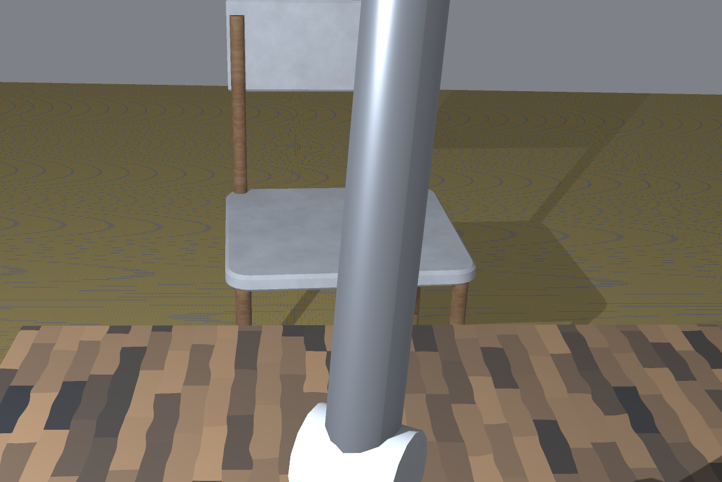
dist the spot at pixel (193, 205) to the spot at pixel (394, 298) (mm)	2625
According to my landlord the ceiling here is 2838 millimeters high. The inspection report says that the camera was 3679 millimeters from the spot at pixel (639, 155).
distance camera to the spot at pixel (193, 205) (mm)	3026
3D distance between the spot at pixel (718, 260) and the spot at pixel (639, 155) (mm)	996
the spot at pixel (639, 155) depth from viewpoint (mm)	3679
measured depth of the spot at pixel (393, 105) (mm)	437
